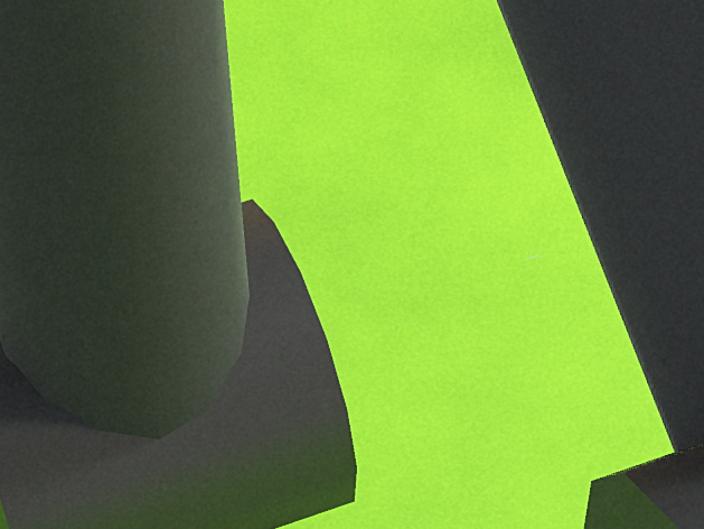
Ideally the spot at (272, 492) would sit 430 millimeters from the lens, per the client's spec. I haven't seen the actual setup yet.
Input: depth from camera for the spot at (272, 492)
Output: Approximately 842 millimeters.
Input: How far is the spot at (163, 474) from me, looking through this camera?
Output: Approximately 832 millimeters.
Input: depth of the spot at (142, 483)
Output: Approximately 831 millimeters.
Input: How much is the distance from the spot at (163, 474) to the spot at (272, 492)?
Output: Approximately 20 millimeters.
